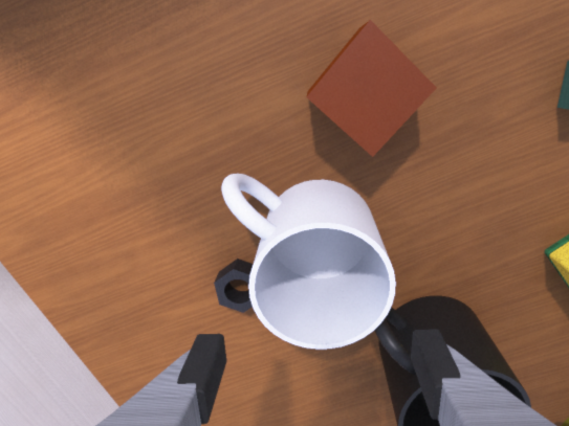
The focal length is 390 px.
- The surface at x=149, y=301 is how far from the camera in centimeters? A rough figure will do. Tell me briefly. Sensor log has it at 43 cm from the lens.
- The depth is 43 cm.
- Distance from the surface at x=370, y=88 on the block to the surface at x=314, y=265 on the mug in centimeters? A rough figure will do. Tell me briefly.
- It comes to 19 cm.
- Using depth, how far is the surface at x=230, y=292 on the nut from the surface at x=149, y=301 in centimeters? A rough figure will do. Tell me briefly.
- Straight line: 9 cm.
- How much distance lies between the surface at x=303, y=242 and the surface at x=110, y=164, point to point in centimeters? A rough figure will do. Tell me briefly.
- Straight line: 19 cm.
